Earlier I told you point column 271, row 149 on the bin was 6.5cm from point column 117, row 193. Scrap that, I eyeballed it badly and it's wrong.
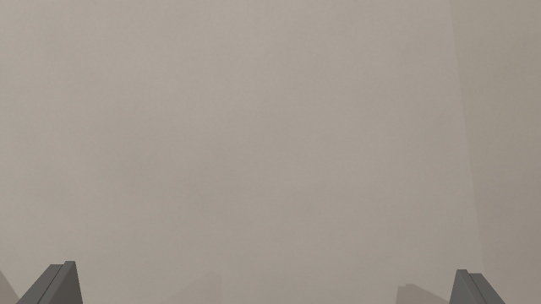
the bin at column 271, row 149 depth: 14.9cm
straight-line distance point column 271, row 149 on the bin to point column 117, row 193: 5.3cm
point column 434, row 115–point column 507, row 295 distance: 8.1cm
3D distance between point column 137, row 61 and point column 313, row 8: 5.2cm
